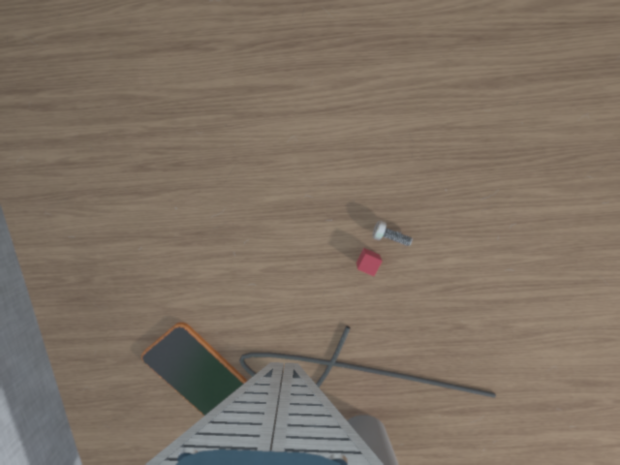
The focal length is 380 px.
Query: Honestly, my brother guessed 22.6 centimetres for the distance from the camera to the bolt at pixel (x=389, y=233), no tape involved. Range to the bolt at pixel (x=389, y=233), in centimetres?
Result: 38
